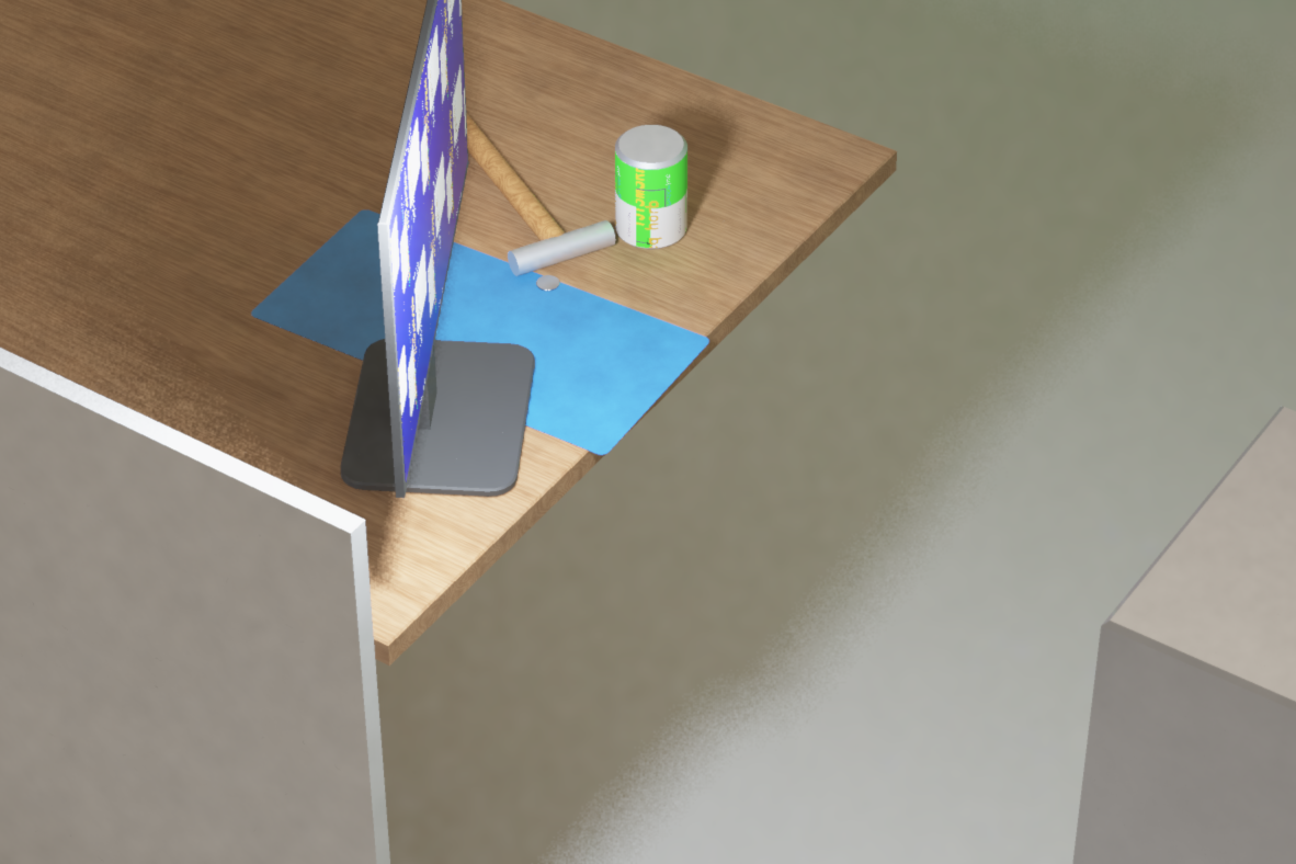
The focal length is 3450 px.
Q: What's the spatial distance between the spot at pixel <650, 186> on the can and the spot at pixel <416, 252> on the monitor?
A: 48 cm
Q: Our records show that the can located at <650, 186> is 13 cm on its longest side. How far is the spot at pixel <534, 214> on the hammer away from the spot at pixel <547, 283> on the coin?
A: 9 cm
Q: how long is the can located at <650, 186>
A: 13 cm
